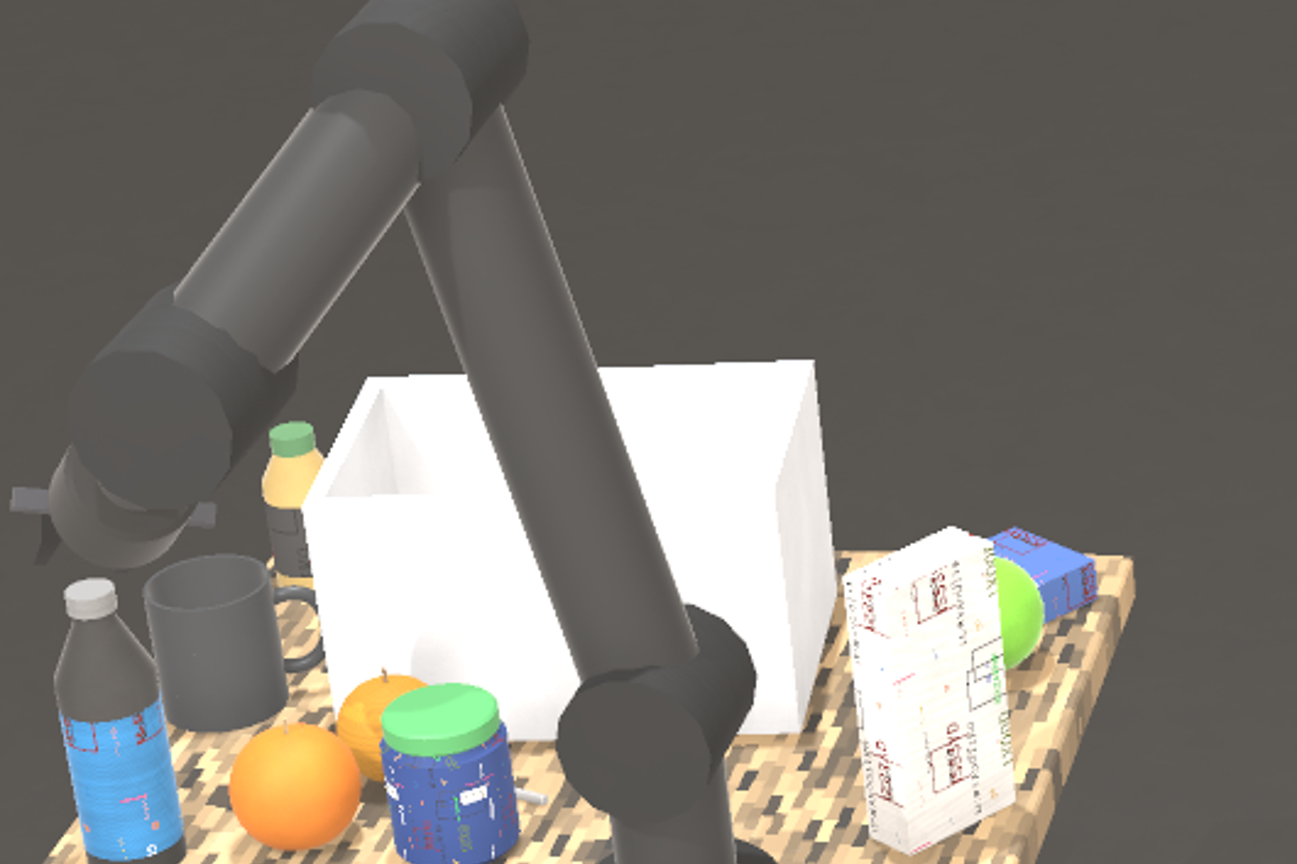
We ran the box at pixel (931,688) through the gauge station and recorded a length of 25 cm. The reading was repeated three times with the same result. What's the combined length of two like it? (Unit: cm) 50 cm
